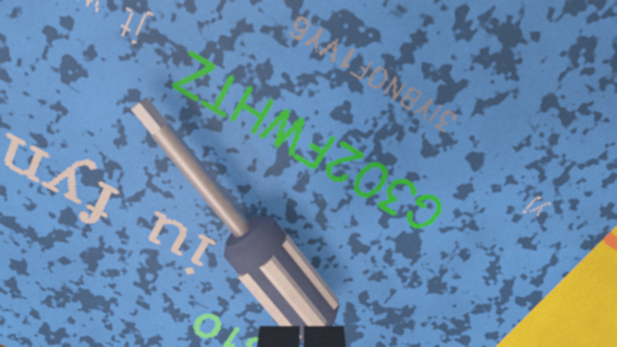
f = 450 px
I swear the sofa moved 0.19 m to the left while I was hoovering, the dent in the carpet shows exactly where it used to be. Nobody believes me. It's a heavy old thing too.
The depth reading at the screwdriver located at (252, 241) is 0.15 m.
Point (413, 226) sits 0.16 m from the camera.
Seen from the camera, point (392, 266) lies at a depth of 0.17 m.
